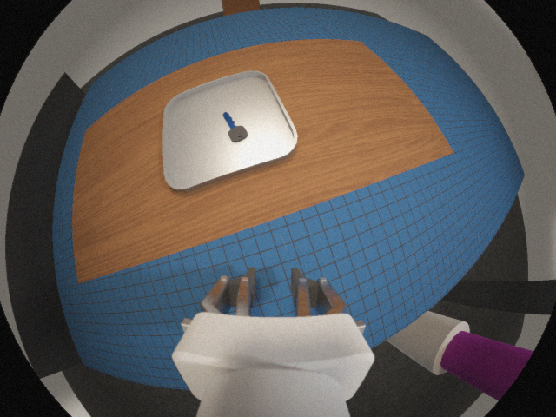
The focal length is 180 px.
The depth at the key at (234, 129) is 19.5 centimeters.
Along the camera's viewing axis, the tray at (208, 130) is 19.9 centimeters out.
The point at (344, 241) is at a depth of 17.3 centimeters.
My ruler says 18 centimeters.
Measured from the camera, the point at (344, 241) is 18 centimeters away.
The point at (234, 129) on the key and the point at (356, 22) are 62 centimeters apart.
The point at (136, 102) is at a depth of 23.5 centimeters.
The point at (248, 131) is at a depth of 20.6 centimeters.
